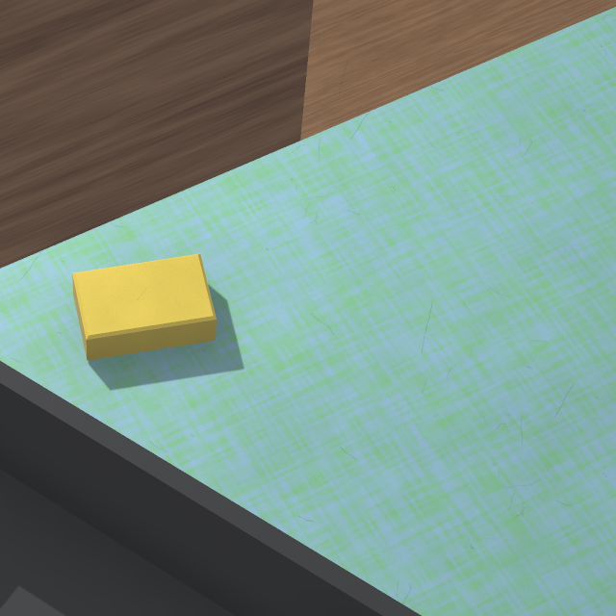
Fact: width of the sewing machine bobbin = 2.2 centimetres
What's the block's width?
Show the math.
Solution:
Depth: about 100.6 cm
Endpoints: (137, 262), (151, 349)
Apparent size = sqrt((151 - 137)^2 + (349 - 262)^2) = 88 px
Focal length: about 2320 px
Physical size = depth * apparent size / focal length = 100.6 * 88 / 2320 = 3.8 cm
